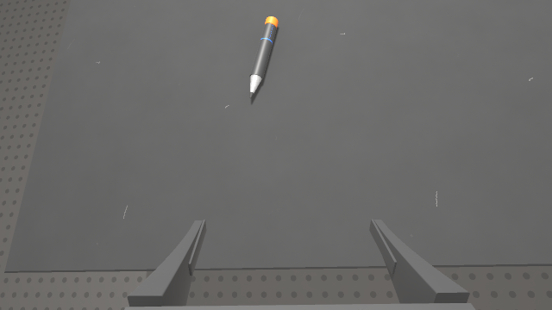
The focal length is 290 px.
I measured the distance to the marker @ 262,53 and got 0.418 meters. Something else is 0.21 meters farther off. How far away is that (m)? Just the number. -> 0.628
